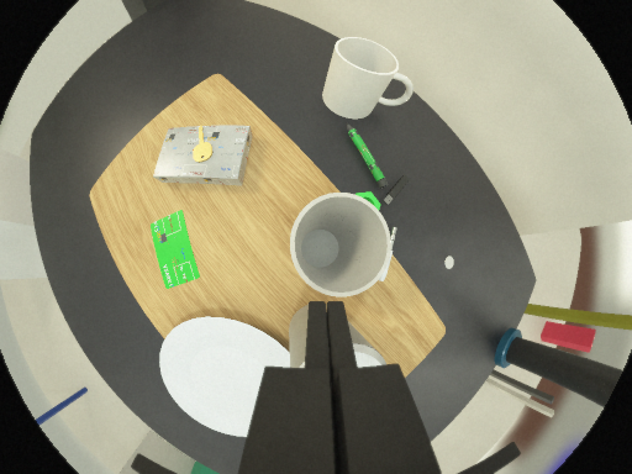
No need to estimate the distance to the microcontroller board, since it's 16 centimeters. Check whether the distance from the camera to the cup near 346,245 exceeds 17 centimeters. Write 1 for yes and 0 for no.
1
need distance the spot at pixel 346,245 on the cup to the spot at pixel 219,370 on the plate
22 centimeters
